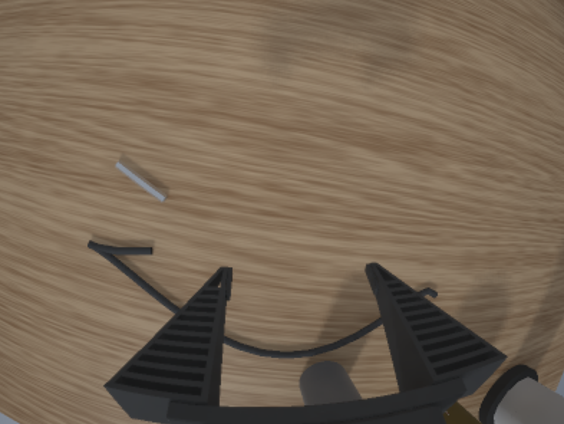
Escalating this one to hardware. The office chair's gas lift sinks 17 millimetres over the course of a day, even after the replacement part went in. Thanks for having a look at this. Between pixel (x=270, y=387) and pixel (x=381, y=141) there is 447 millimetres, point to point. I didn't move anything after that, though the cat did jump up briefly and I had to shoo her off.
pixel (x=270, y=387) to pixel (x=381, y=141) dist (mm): 447
